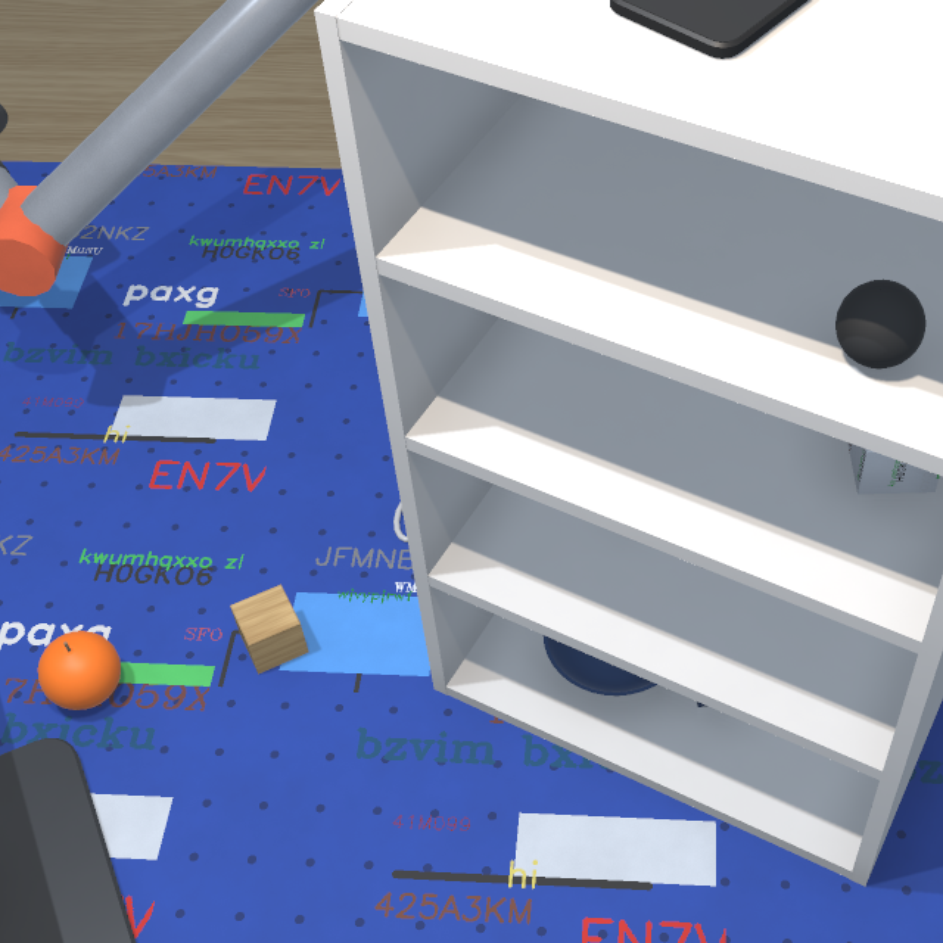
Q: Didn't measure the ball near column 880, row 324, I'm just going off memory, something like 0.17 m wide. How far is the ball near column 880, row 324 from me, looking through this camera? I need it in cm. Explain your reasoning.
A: Physical span: about 4.1 cm
Endpoints: (836, 324), (924, 324)
Apparent span = 924 - 836 = 88 px
Focal length: about 1430 px
Distance = focal length * physical span / apparent span = 1430 * 4.1 / 88 = 66.6 cm
